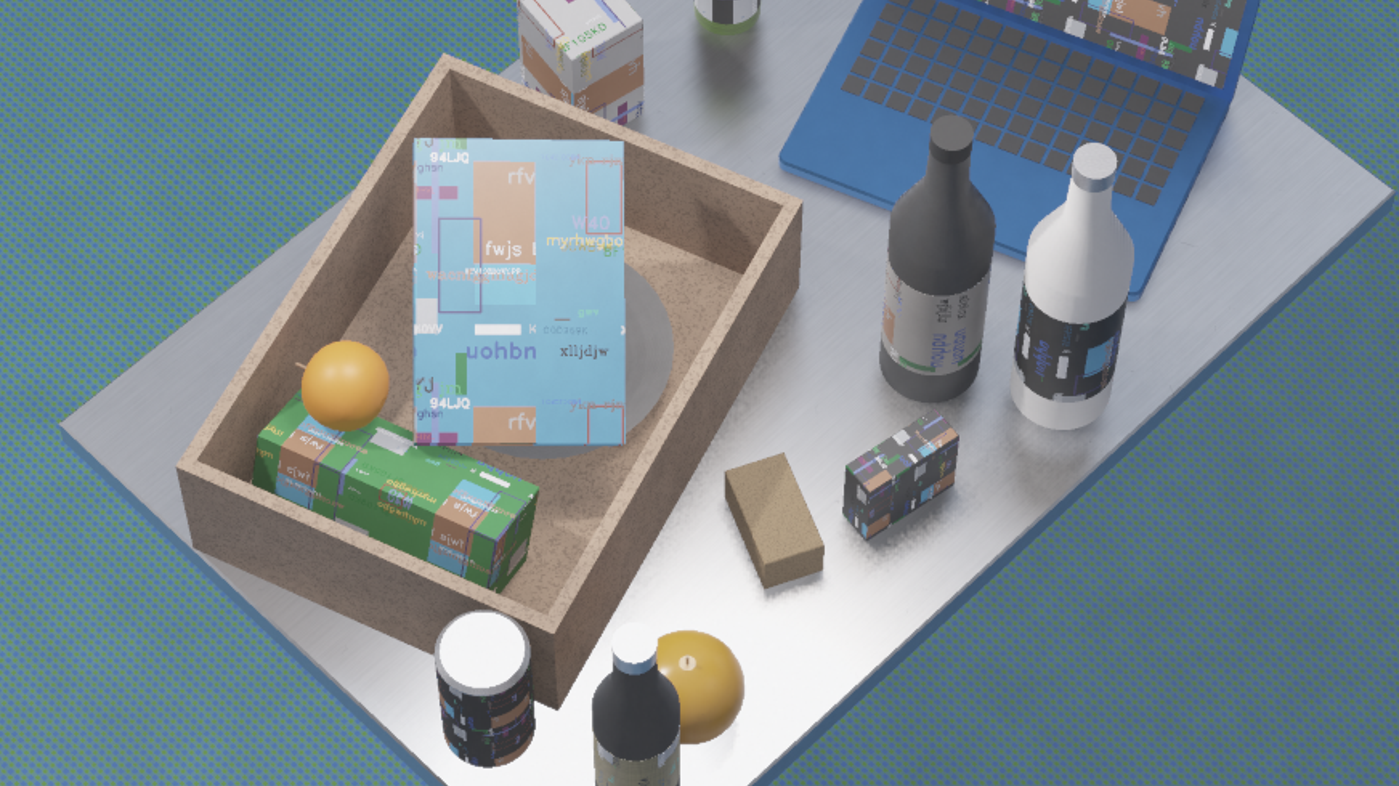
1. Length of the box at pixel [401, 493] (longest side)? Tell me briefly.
0.21 meters, roughly.
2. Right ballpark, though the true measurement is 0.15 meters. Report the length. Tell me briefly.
The answer is 0.15 meters.
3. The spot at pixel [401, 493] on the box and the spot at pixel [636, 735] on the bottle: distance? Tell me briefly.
Straight line: 0.2 meters.
